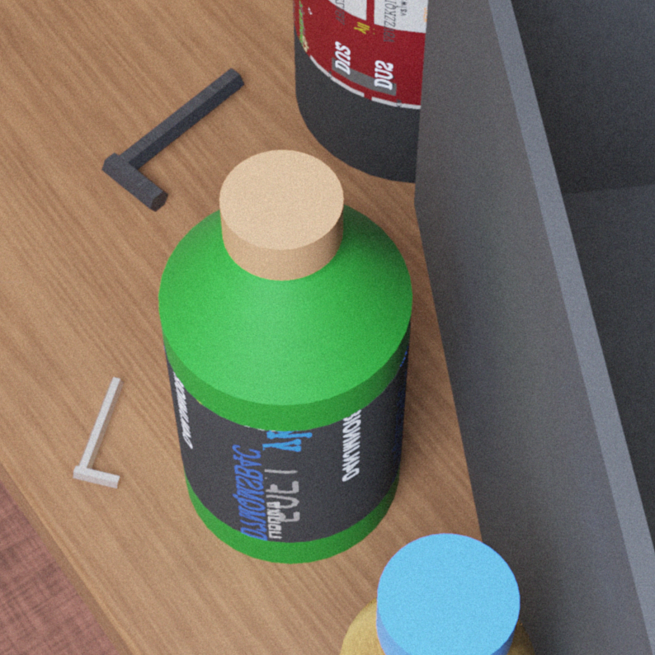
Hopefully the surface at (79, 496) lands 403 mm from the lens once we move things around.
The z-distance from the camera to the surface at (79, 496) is 524 mm.
